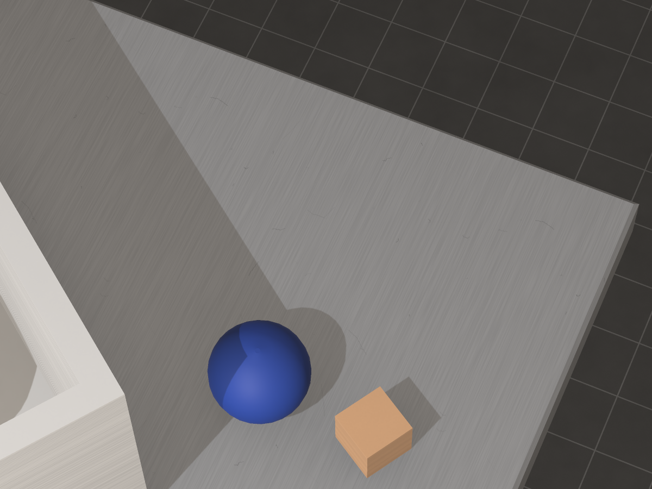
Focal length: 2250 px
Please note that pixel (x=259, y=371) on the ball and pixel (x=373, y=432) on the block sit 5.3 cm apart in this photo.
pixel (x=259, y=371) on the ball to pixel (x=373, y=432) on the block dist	5.3 cm
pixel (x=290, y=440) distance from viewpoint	93.9 cm
